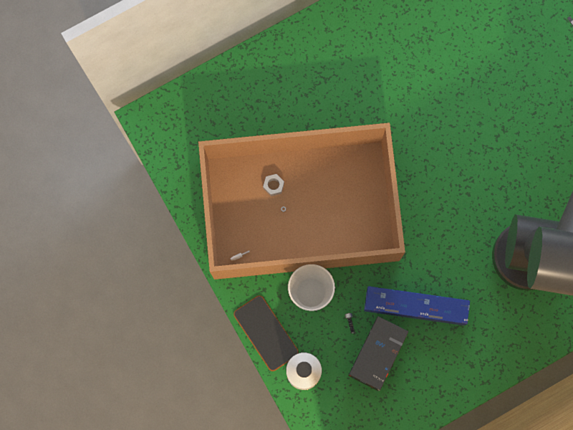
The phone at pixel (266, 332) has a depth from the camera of 7.4 feet.
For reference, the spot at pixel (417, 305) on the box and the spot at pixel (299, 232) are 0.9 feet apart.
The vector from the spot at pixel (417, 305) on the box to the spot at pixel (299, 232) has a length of 0.9 feet.
